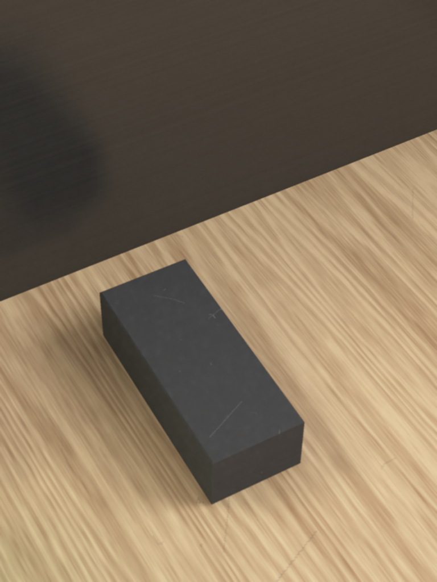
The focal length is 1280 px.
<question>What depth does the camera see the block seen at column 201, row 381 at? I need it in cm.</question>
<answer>48.1 cm.</answer>
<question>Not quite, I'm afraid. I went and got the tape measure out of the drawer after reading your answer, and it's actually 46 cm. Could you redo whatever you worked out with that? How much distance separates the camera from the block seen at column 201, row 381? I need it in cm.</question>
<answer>46 cm.</answer>
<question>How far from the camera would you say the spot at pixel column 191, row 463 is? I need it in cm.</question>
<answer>46 cm.</answer>
